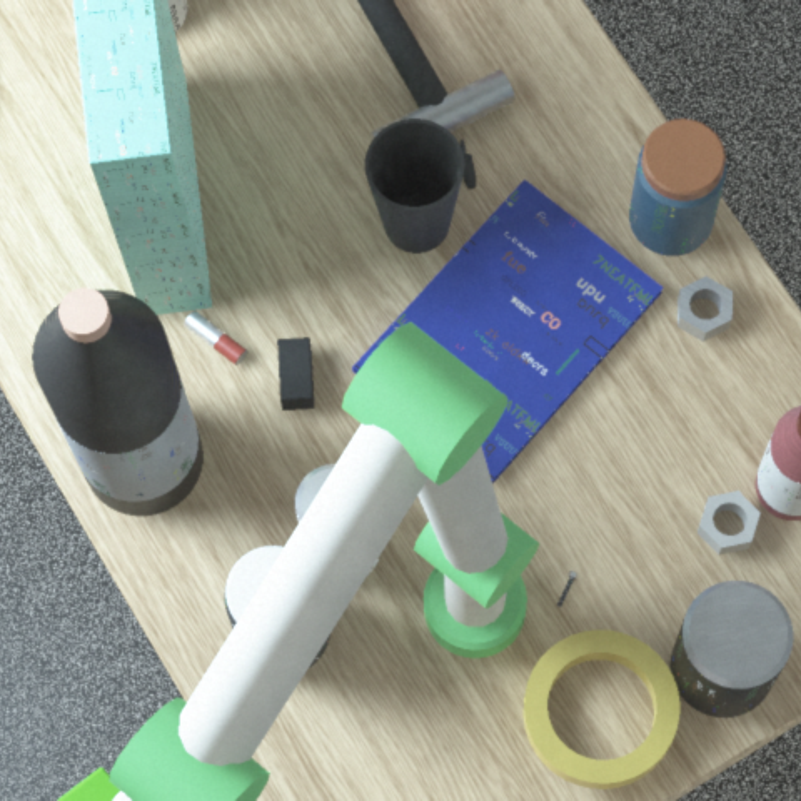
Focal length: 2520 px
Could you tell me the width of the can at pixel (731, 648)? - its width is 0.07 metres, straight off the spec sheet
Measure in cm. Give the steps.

Real span ≈ 7.0 cm (as stated)
There's nothing to calculate: the width is 7.0 cm.
